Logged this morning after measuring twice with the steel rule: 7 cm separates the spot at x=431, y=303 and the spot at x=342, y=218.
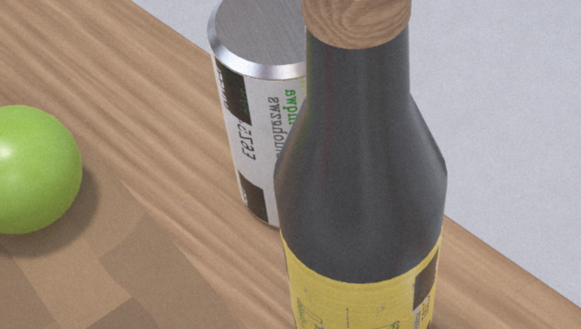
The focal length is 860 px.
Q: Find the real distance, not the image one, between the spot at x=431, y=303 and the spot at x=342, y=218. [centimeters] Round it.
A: 7
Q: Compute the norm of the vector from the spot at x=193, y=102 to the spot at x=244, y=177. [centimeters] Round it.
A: 8
